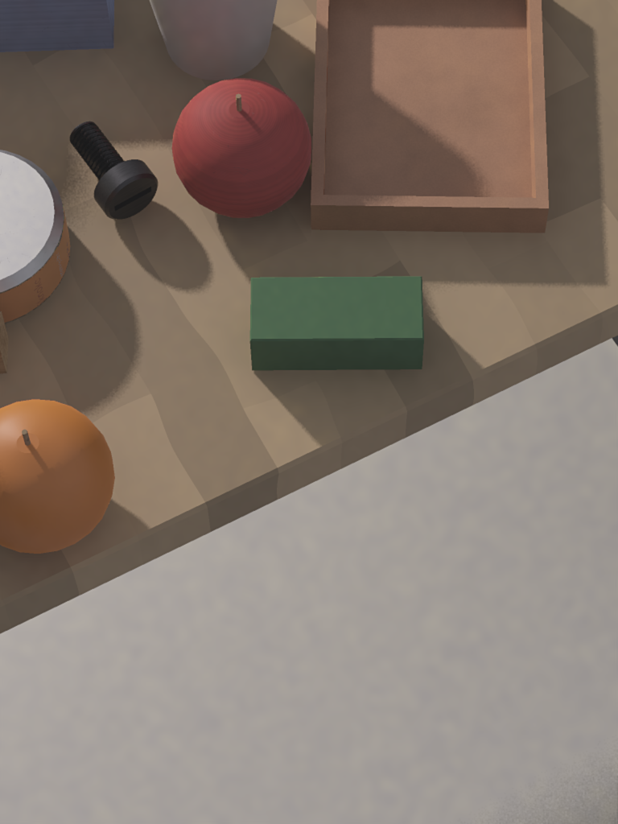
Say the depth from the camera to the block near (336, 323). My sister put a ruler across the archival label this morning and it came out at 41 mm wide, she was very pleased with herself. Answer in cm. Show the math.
True span ≈ 4.3 cm
Edges: (336, 276), (337, 369)
Apparent span = sqrt((337 - 336)^2 + (369 - 276)^2) = 93 px
Focal length ≈ 2080 px
Distance = focal length * true span / apparent span = 2080 * 4.3 / 93 = 96.2 cm
